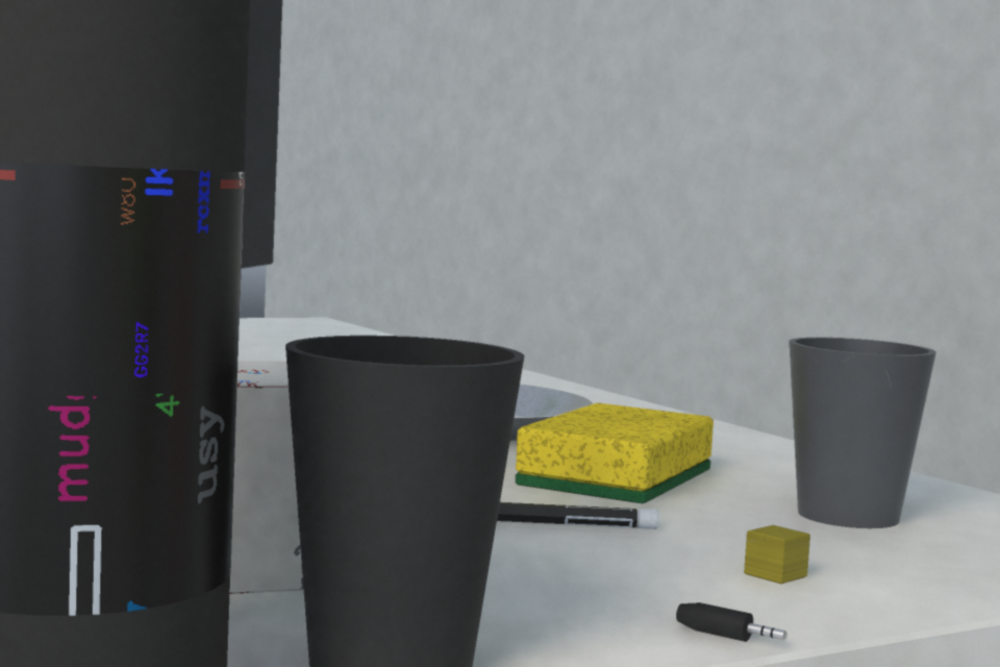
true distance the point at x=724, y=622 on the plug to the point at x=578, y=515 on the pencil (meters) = 0.163
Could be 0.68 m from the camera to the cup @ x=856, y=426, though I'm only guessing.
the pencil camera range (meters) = 0.683
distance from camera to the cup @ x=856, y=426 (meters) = 0.701
